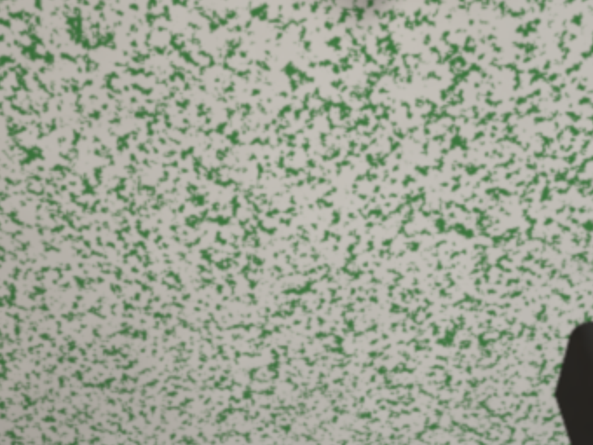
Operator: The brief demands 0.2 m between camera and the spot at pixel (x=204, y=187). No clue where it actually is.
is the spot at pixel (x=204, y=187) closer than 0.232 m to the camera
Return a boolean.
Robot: false
